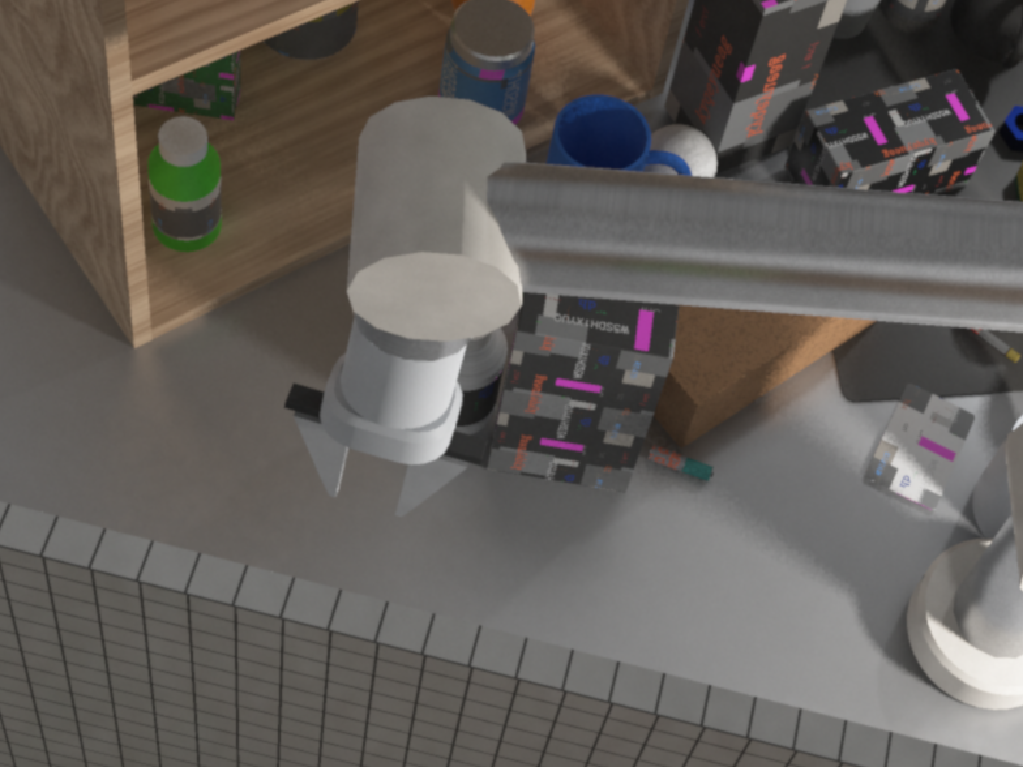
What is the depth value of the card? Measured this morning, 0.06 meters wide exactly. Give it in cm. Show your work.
Actual size = 6.0 cm (given)
Edge pixels: (886, 430), (955, 462)
Size in pixels = √((955 − 886)² + (462 − 430)²) = 76 px
Focal length ≈ 2050 px
Depth = focal length × actual size / size in pixels = 2050 × 6.0 / 76 = 161.8 cm
